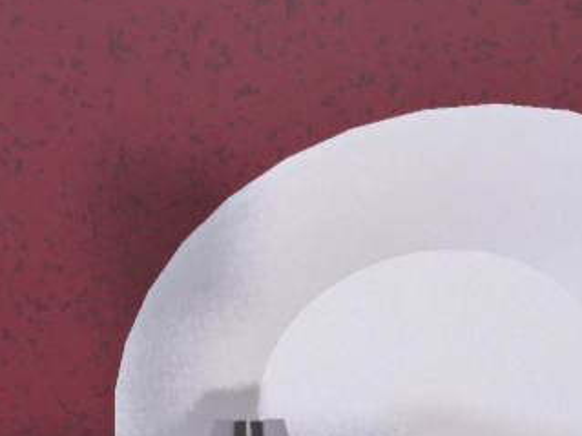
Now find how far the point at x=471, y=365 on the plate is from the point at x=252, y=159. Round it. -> 0.07 metres
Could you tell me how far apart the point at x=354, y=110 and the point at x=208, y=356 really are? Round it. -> 0.06 metres
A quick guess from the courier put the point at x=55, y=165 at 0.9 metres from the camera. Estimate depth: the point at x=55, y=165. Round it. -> 0.15 metres
